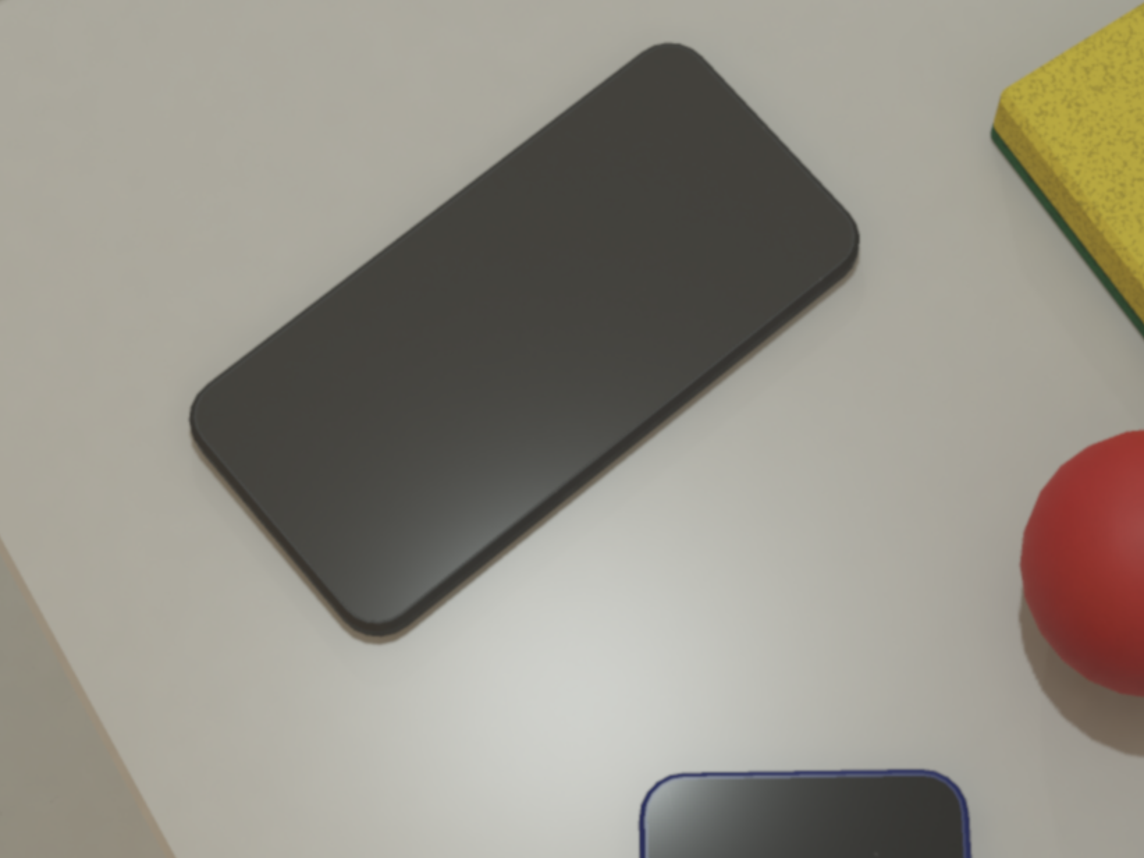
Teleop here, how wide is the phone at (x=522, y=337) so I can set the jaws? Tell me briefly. My estimate is 7.7 cm.
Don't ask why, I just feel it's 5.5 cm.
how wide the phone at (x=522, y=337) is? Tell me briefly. Around 7.7 cm across.
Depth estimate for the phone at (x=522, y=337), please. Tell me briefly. Maybe 78 cm.
